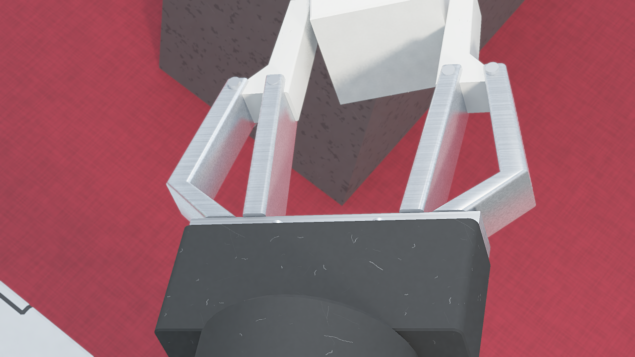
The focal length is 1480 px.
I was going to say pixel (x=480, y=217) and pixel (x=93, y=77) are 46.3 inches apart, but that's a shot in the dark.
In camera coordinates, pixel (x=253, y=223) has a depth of 18.8 inches.
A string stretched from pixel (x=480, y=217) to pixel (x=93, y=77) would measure 53.4 inches.
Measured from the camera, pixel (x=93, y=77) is 69.9 inches away.
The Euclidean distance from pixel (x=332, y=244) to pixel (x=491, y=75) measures 3.3 inches.
